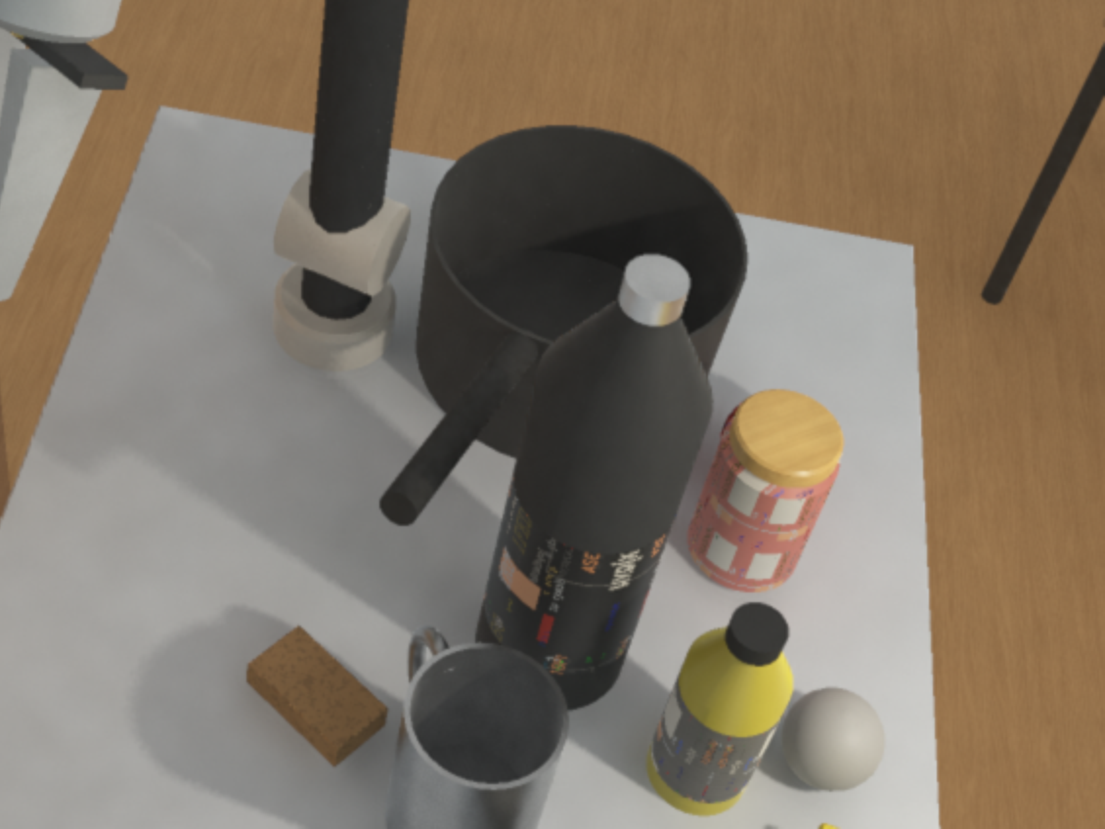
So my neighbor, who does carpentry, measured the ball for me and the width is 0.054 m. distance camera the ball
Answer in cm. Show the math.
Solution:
Actual span ≈ 5.4 cm (from the question)
Edges: (783, 740), (883, 740)
Span in pixels = 883 − 783 = 100 px
Focal length ≈ 1820 px
Depth = focal length × actual span ÷ span in pixels = 1820 × 5.4 ÷ 100 = 98.3 cm
